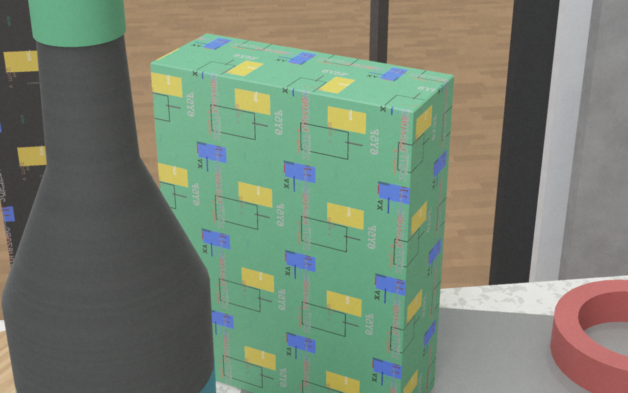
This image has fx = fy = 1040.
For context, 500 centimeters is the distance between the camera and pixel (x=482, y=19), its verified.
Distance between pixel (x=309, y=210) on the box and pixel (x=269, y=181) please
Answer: about 3.1 centimeters
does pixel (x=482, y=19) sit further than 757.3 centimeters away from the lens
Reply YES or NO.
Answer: NO
